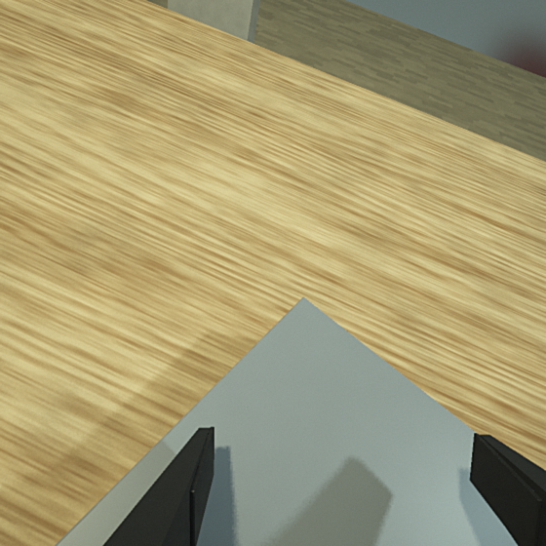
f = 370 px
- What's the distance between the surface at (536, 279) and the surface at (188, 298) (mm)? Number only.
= 292
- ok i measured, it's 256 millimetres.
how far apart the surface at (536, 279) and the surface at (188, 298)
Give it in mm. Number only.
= 256
